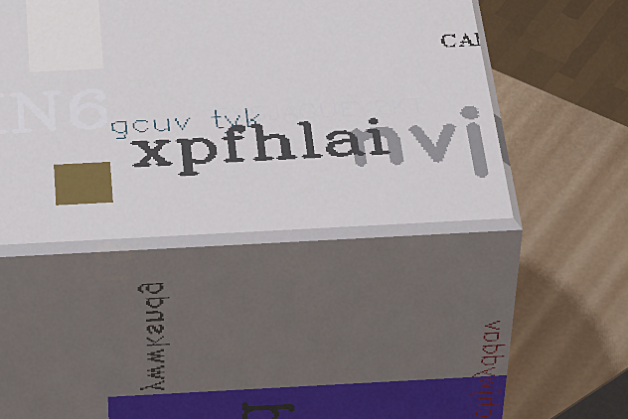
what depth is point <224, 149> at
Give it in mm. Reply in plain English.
The scene depth at point <224, 149> is 297 millimeters.
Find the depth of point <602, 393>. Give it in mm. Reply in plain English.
The z-distance from the camera to point <602, 393> is 456 millimeters.
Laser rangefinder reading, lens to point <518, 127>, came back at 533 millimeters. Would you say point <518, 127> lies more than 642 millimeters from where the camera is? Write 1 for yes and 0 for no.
0
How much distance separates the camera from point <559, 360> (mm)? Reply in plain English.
Along the camera's viewing axis, point <559, 360> is 497 millimeters out.
